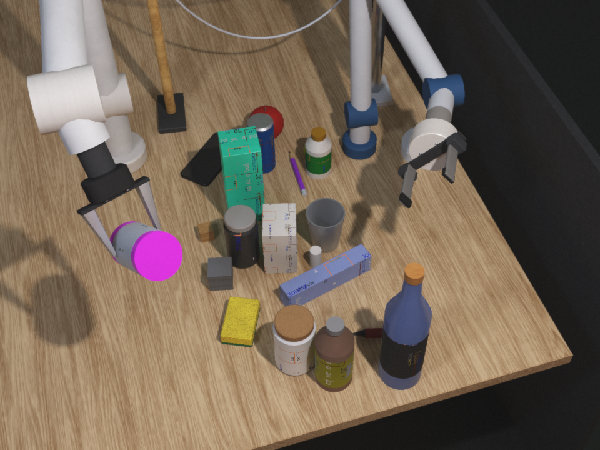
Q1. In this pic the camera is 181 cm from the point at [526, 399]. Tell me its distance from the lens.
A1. 181 cm.

